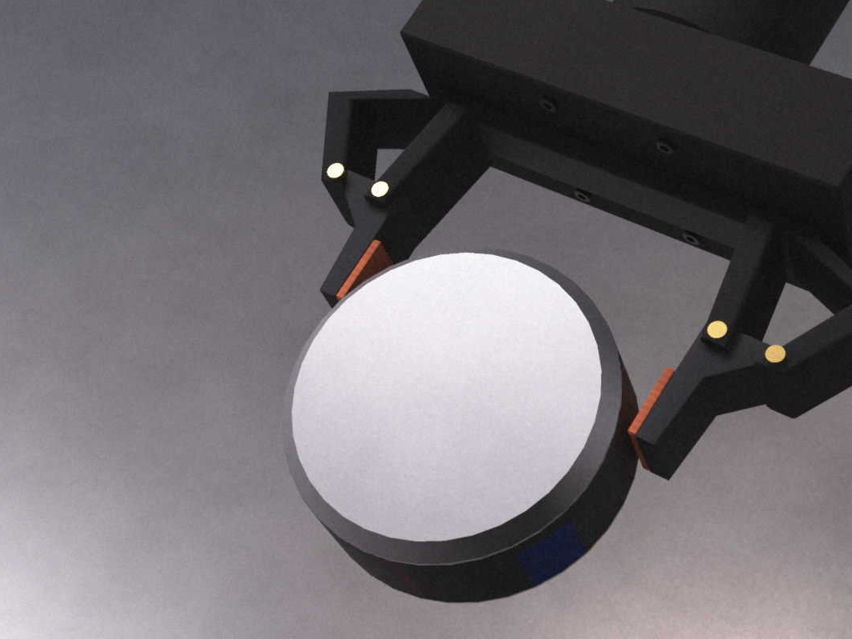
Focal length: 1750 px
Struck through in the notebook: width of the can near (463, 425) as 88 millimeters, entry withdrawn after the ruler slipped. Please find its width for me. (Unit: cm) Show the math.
Depth ≈ 41.7 cm
Endpoints: (299, 492), (623, 363)
Size in the image = √((623 - 299)² + (492 - 363)²) = 349 px
Physical size = depth × size in the image / focal length = 41.7 × 349 / 1750 = 8.3 cm
